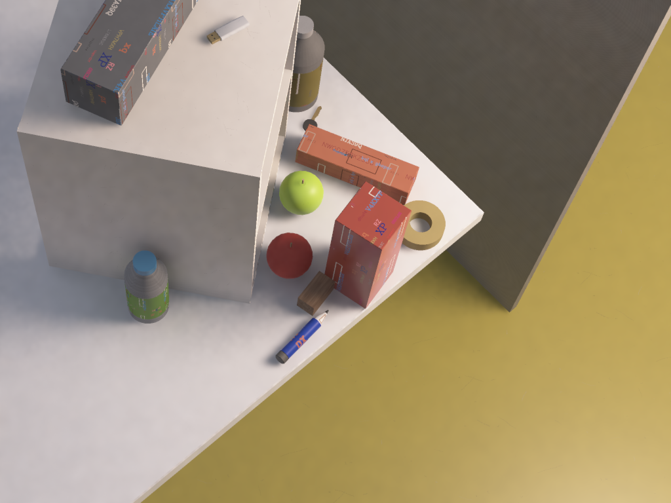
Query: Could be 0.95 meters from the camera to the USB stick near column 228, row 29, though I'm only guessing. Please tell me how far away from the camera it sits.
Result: Maybe 1.62 meters.
